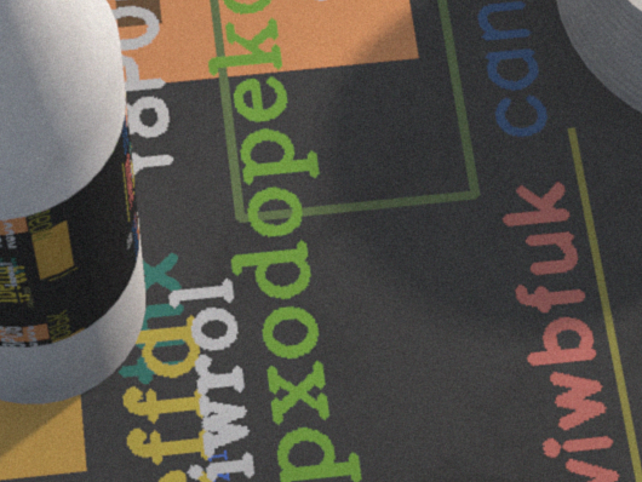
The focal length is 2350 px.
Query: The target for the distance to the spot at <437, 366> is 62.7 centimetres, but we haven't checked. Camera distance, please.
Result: 64.3 centimetres
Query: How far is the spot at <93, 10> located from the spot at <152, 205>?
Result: 15.4 centimetres
